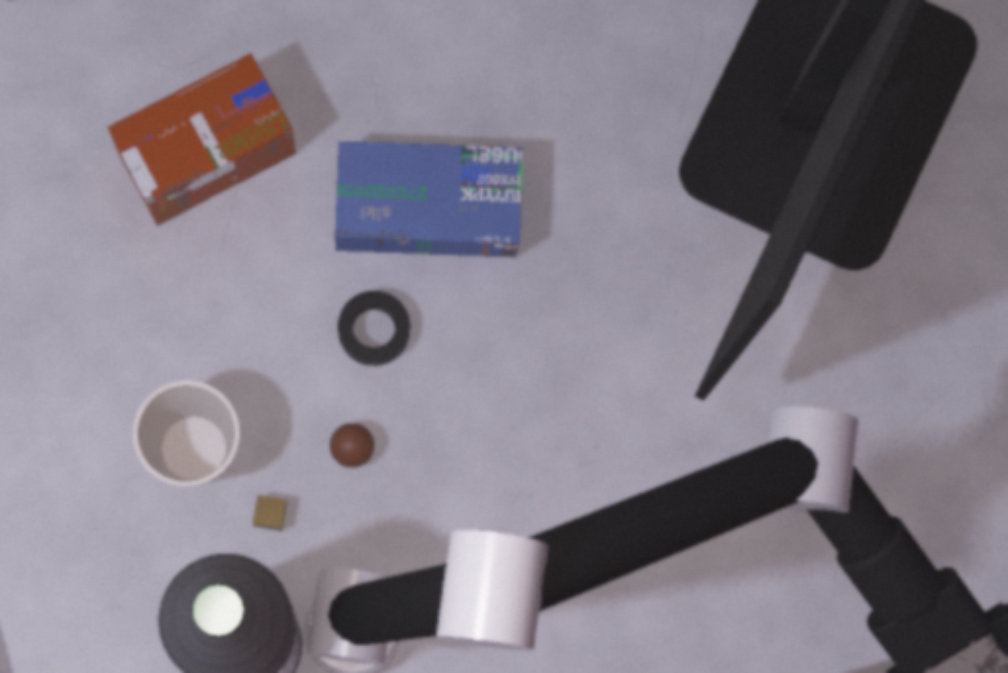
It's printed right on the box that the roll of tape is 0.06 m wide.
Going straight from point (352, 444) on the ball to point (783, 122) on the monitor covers 0.47 m.
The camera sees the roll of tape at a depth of 2.12 m.
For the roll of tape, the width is 0.06 m.
